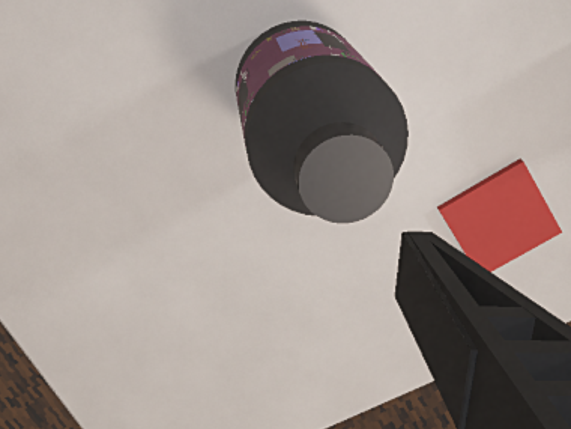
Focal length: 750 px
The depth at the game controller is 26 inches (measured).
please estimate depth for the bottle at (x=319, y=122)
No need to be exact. 10 inches
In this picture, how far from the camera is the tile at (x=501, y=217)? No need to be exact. 15 inches
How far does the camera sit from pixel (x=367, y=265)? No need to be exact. 15 inches
